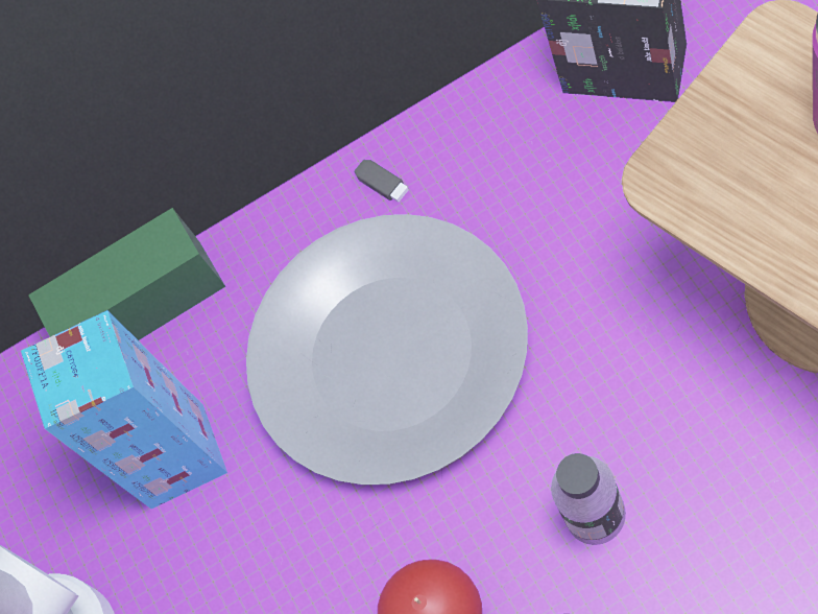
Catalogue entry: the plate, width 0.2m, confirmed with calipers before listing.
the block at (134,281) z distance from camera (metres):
1.2
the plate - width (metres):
0.2
